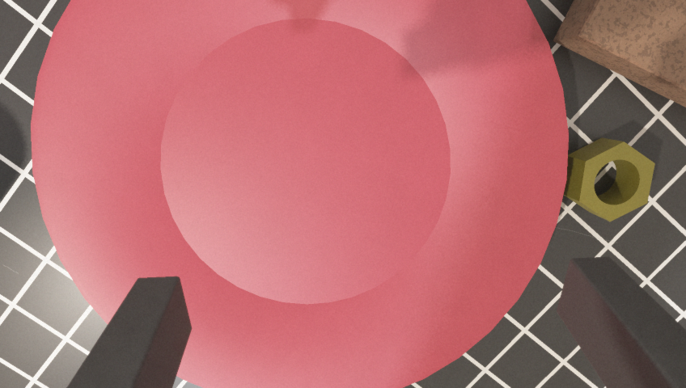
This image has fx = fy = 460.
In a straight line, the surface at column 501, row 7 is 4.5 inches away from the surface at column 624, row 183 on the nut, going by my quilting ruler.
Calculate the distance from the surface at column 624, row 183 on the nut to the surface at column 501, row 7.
4.5 inches
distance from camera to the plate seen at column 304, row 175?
9.4 inches
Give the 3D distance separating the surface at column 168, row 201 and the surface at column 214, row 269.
1.7 inches
